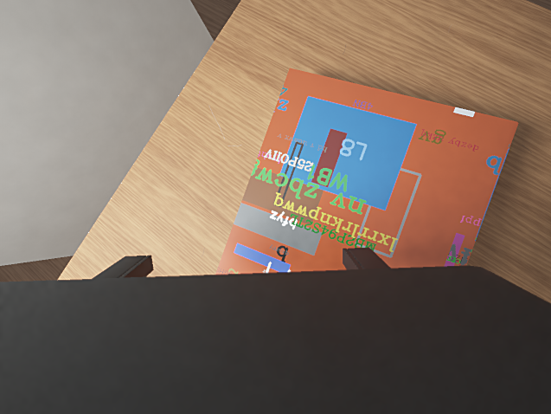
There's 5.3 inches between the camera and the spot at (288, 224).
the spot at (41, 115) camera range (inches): 13
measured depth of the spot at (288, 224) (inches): 5.3
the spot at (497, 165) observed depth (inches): 4.6
